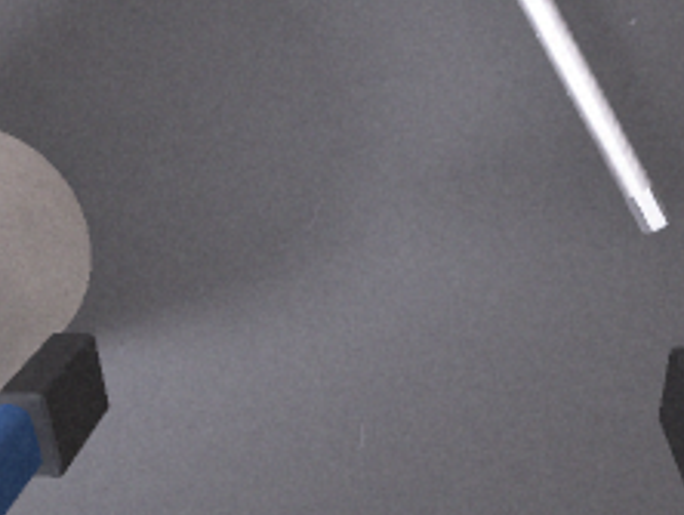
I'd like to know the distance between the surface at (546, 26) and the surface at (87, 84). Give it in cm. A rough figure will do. Approx. 11 centimeters.
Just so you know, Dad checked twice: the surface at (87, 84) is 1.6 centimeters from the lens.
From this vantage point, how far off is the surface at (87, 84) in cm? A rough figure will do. I think there's been a mix-up: it looks like 20 centimeters, not 1.6 centimeters.
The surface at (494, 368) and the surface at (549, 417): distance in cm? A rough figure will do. Approx. 2 centimeters.
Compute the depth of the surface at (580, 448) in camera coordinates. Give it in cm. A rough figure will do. Approx. 19 centimeters.
